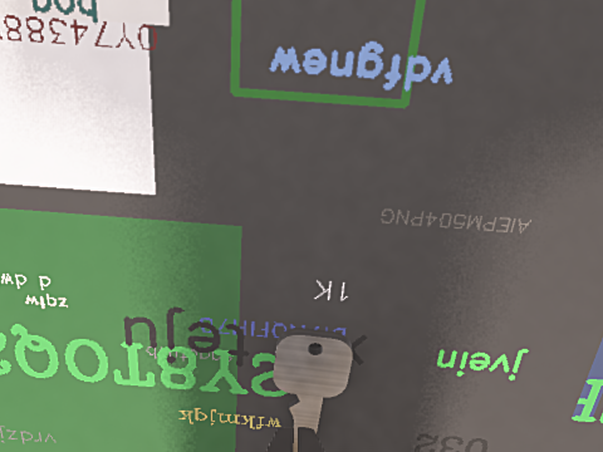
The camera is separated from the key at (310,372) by 152 mm.
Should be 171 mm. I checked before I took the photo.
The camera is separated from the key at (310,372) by 171 mm.
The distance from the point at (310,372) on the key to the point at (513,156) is 83 mm.
